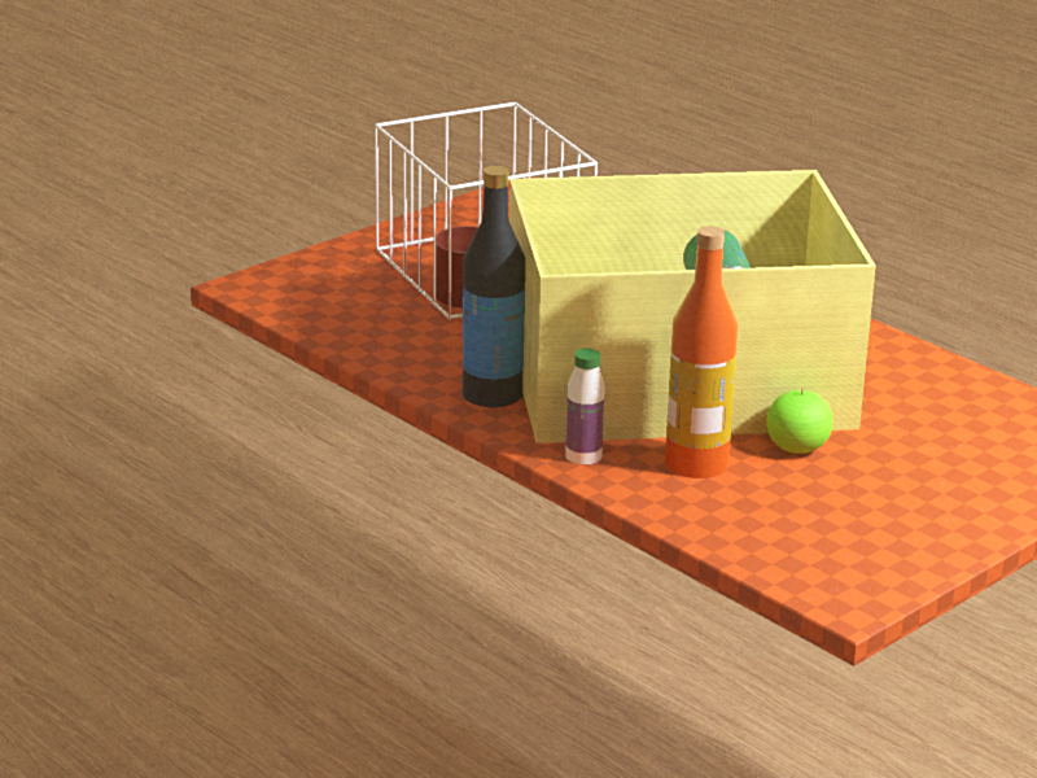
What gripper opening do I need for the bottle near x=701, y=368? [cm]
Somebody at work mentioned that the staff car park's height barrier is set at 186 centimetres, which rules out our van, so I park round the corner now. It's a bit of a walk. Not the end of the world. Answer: 7
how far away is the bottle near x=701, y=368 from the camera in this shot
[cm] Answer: 270
